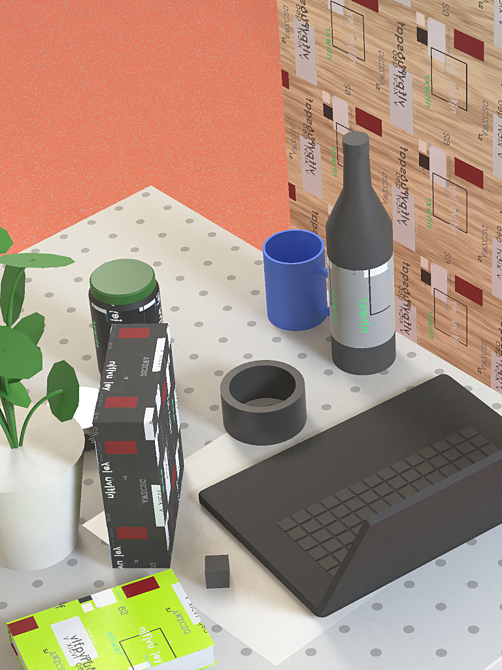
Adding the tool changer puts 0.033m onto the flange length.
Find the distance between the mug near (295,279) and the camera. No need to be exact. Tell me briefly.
Maybe 2.4m.

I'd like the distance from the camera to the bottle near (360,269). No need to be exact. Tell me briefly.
2.3m or so.

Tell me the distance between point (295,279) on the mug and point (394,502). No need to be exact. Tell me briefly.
Approximately 0.4m.

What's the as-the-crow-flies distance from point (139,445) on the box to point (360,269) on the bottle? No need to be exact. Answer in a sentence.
It comes to 0.4m.

